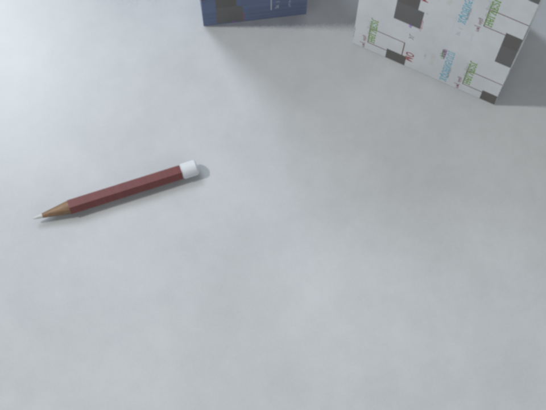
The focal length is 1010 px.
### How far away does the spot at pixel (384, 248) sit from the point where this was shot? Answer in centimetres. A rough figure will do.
59 cm

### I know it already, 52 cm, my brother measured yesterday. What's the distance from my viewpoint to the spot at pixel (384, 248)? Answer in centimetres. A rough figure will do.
52 cm

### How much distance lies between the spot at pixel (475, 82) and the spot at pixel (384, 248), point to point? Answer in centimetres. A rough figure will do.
11 cm

